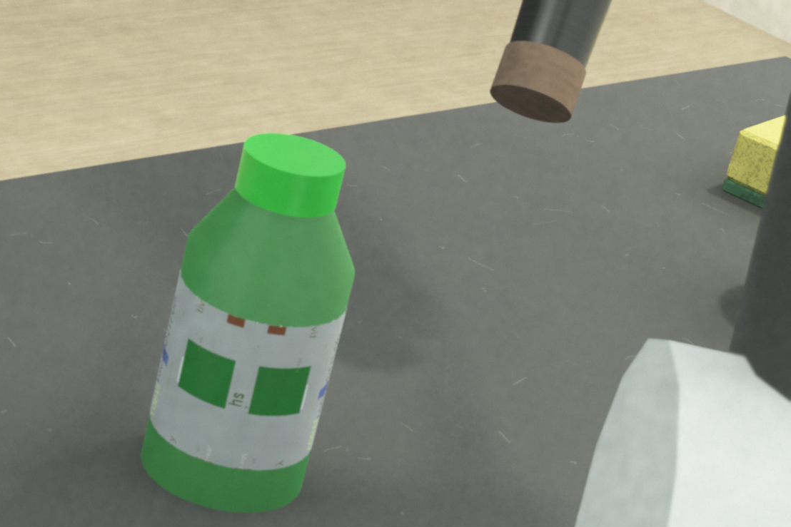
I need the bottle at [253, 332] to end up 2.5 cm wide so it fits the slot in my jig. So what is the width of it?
5 cm
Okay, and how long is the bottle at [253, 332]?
11.4 cm
